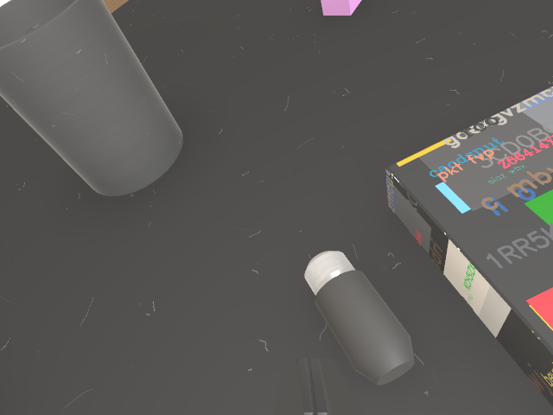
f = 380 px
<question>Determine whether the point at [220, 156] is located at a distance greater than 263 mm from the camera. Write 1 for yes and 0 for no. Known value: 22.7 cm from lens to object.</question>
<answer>0</answer>
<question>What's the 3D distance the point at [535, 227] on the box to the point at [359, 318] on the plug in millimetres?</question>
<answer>~62 mm</answer>
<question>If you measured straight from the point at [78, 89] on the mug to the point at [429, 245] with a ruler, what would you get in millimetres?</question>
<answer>~170 mm</answer>
